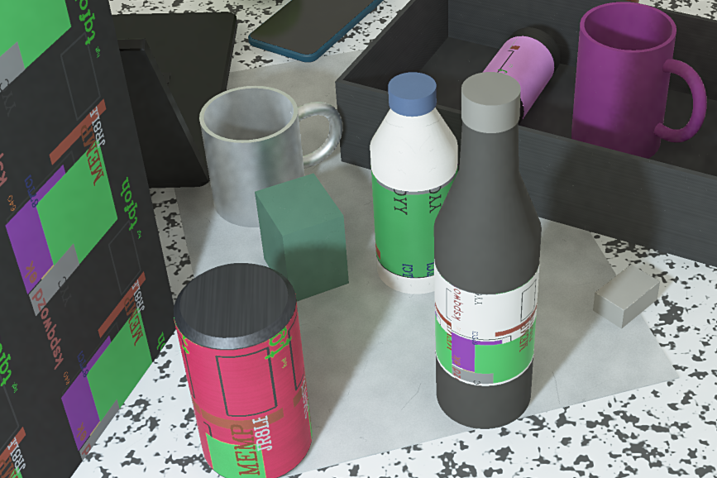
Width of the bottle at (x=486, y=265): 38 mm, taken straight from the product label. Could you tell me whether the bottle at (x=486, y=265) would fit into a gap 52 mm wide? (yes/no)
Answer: yes
